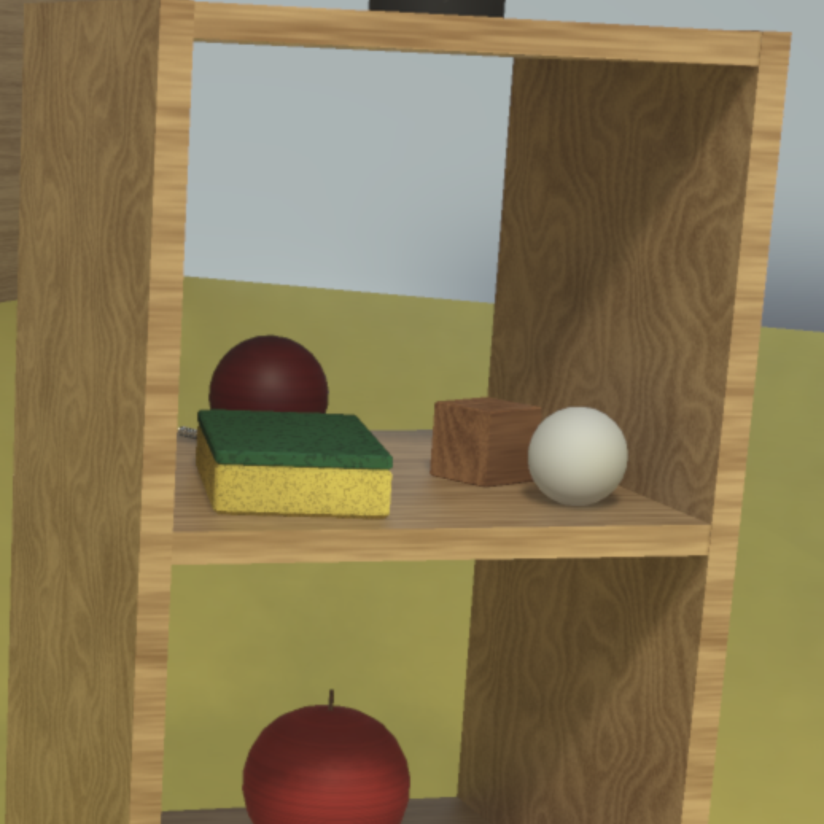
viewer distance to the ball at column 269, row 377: 1055mm
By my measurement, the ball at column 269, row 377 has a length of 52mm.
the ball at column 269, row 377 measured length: 52mm
